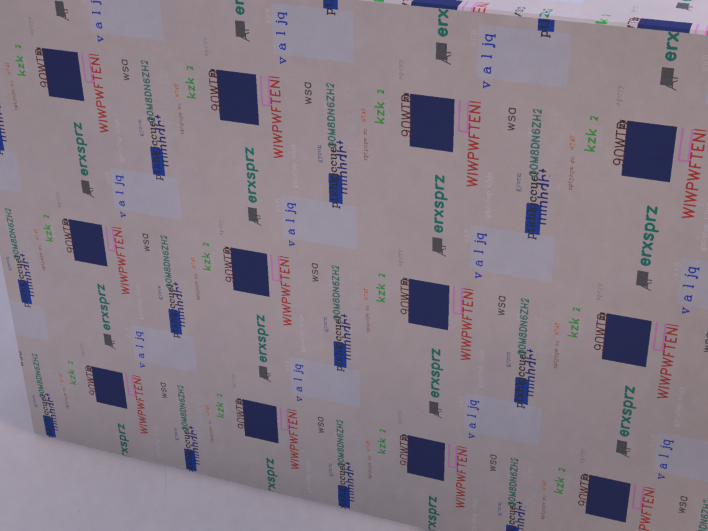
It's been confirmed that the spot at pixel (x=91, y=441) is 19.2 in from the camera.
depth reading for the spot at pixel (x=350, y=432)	17.1 in
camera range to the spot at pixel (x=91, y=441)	19.2 in
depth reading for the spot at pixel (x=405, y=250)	15.3 in
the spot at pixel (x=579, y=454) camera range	15.9 in
